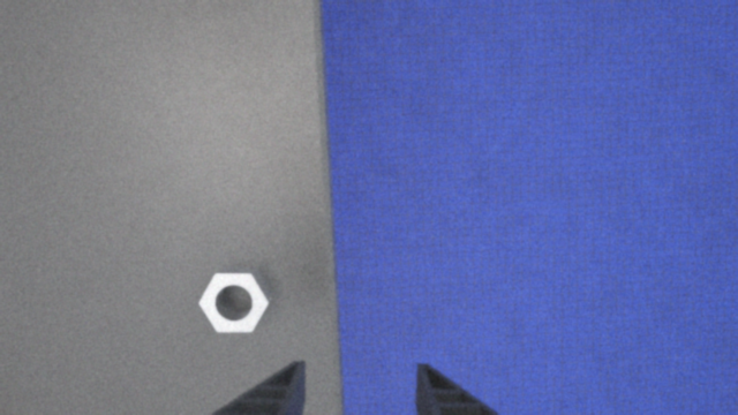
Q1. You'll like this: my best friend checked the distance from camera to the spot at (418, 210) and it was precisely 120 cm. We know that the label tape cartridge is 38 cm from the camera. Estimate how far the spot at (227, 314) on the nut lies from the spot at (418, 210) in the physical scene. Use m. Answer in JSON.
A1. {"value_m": 1.01}

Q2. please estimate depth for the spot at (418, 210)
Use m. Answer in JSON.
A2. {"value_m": 1.2}

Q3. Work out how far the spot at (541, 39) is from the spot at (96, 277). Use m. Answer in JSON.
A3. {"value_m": 1.196}

